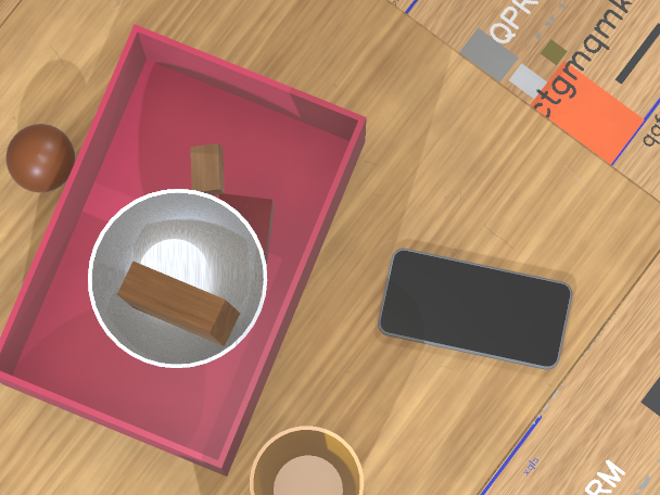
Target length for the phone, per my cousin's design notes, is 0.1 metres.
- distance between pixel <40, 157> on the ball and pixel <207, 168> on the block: 0.14 metres
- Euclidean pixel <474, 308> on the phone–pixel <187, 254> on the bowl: 0.24 metres
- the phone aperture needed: 0.07 metres
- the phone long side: 0.15 metres
